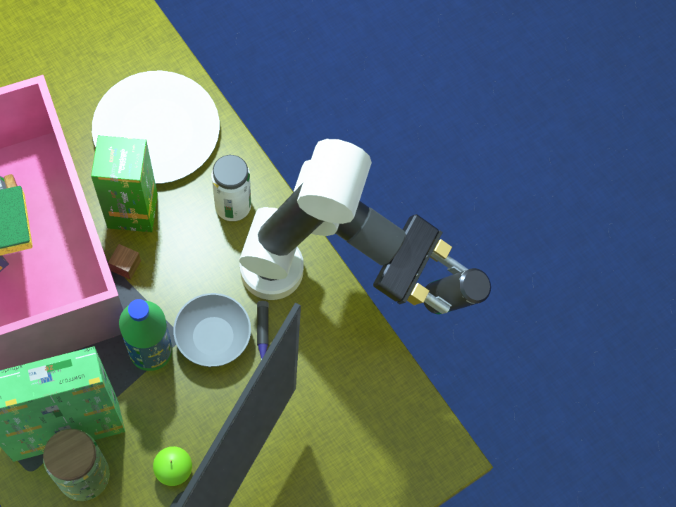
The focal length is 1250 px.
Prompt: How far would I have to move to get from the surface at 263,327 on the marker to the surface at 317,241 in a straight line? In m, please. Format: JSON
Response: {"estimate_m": 0.18}

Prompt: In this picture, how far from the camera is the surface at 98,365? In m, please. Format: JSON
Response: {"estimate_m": 1.72}

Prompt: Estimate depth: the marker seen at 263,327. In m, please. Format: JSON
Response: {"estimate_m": 2.02}

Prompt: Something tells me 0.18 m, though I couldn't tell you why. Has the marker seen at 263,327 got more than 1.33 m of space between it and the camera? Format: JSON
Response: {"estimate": true}

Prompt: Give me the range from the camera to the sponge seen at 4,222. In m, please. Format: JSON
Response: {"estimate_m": 1.93}

